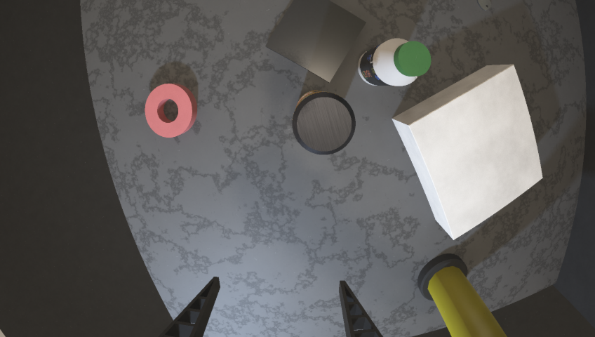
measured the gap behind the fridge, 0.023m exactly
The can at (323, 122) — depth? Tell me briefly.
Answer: It's roughly 0.231m from the lens.
